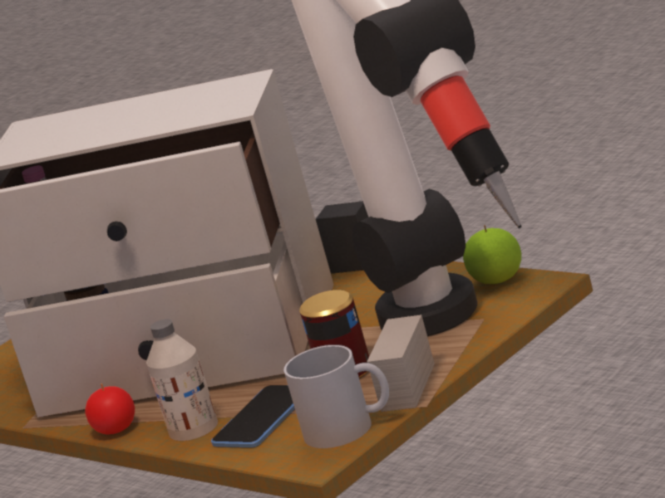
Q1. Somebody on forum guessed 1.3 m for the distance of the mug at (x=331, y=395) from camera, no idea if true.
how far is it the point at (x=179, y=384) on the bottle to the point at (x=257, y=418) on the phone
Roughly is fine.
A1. About 0.1 m

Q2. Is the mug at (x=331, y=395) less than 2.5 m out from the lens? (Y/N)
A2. N

